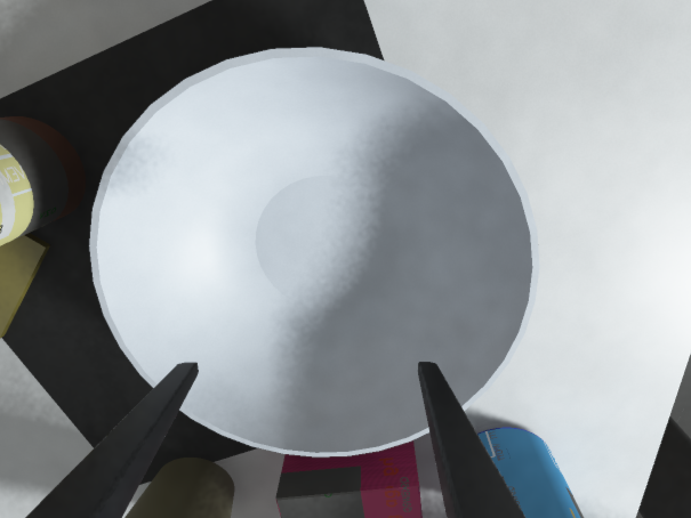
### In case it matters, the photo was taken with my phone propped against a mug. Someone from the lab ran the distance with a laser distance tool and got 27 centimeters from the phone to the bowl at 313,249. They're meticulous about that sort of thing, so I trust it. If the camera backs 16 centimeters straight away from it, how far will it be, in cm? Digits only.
43

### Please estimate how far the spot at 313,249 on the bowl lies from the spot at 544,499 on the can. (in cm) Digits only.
20.9

